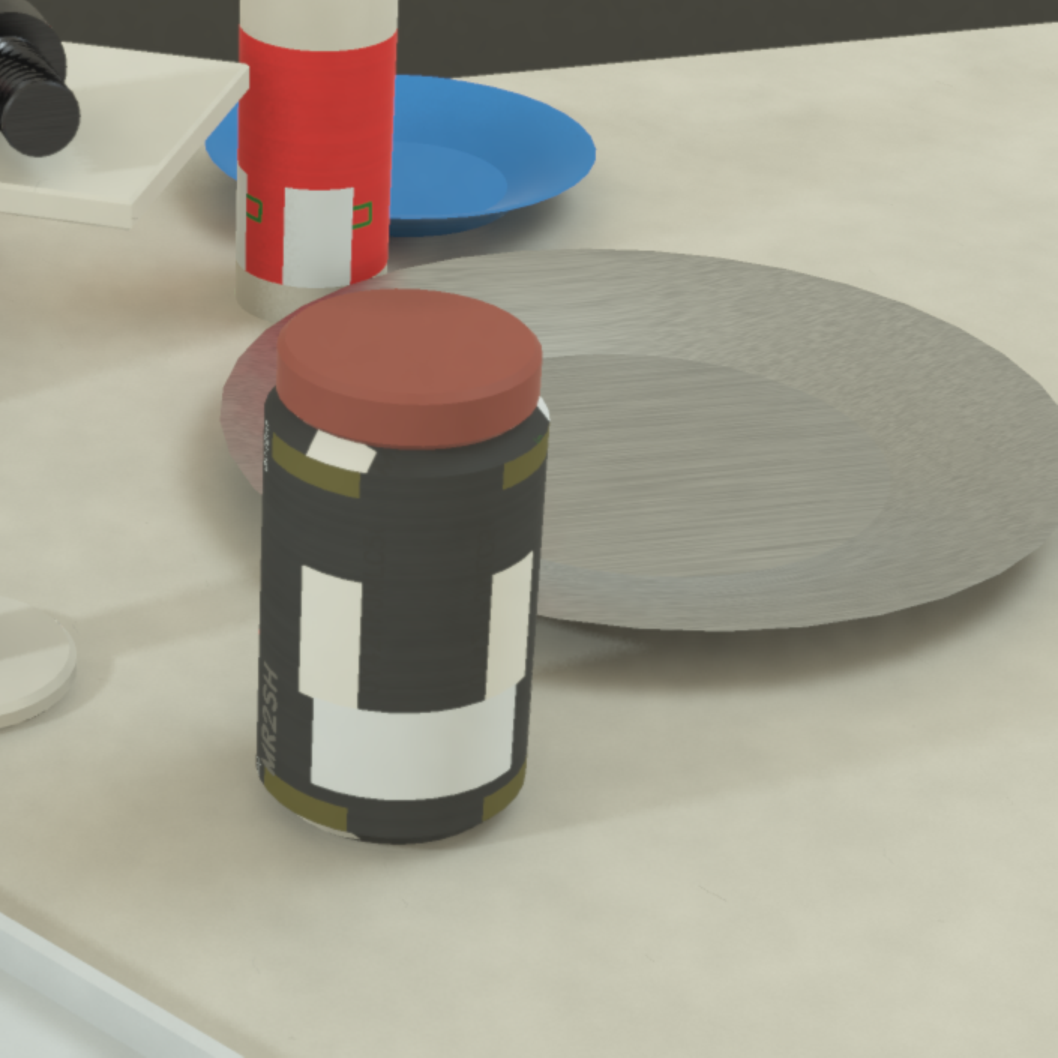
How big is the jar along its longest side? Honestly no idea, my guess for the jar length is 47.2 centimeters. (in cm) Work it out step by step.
Depth ≈ 83.0 cm
Opposite edges: (392, 844), (411, 289)
Apparent span = √((411 − 392)² + (844 − 289)²) = 555 px
Focal length ≈ 3260 px
Physical span = depth × apparent span / focal length = 83.0 × 555 / 3260 = 14.1 cm
